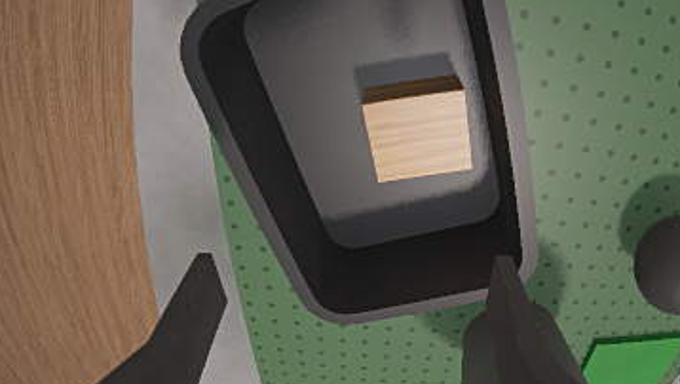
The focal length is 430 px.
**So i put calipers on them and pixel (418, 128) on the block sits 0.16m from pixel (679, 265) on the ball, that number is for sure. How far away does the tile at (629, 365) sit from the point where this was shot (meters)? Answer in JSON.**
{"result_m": 0.285}

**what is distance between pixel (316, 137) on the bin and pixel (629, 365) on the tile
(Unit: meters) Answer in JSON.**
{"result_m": 0.313}

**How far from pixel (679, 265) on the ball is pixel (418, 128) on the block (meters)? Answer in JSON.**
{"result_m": 0.16}

